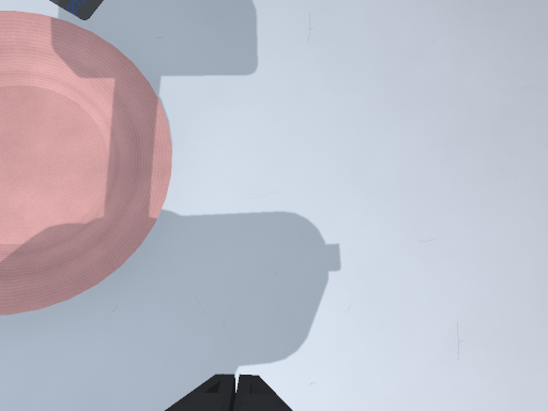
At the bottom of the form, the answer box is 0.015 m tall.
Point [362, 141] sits 0.256 m from the camera.
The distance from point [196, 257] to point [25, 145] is 0.1 m.
